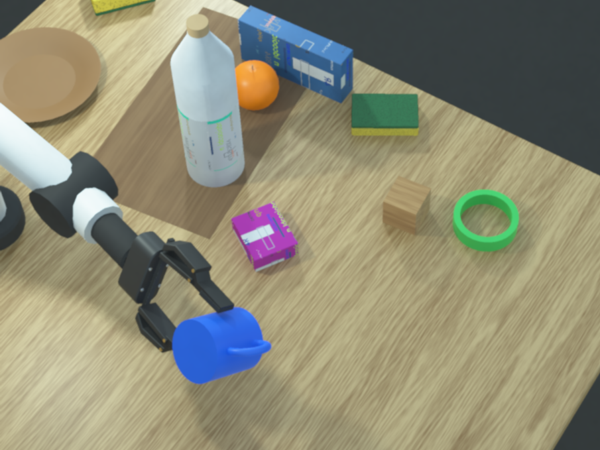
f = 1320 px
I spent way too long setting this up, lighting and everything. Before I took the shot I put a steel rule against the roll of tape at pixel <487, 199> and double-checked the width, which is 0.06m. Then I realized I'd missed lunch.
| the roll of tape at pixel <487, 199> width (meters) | 0.06 |
